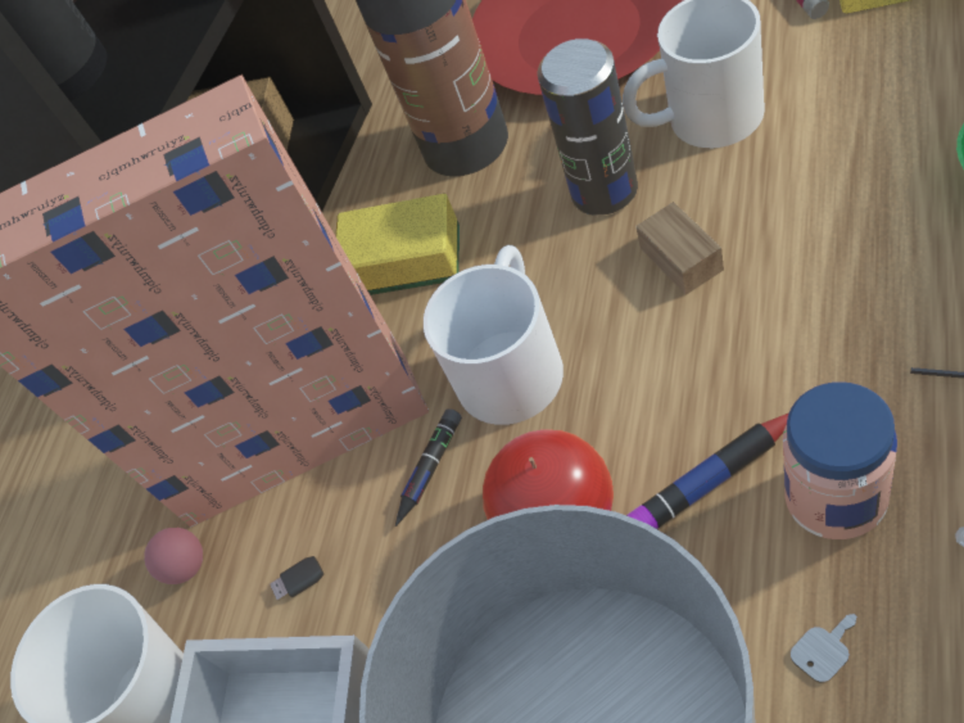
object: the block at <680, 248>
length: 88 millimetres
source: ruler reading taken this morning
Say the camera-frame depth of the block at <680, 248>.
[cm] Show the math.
Physical span ≈ 8.8 cm, as given
Edges: (650, 217), (711, 278)
Span in pixels = sqrt((711 - 650)^2 + (278 - 217)^2) = 86 px
Focal length ≈ 1060 px
Distance from the camera = focal length * physical span / span in pixels = 1060 * 8.8 / 86 = 108.5 cm
